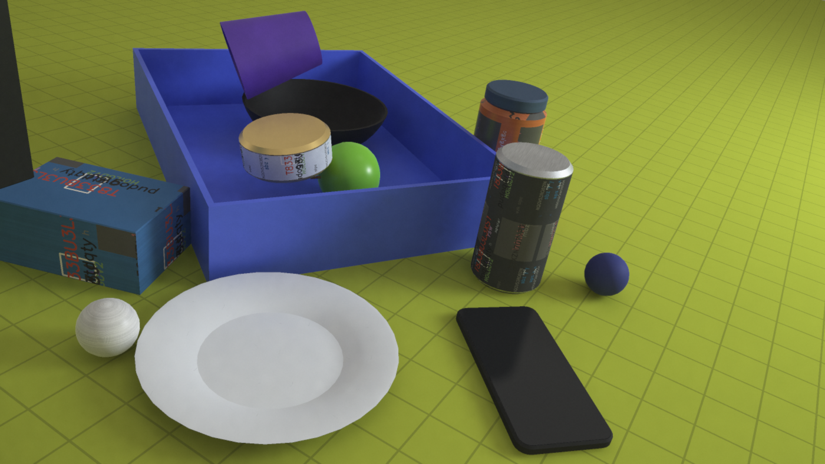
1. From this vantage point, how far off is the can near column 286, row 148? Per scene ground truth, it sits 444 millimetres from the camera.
444 millimetres.
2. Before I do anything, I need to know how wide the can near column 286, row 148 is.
61 millimetres.
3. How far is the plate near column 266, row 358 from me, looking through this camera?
354 millimetres.
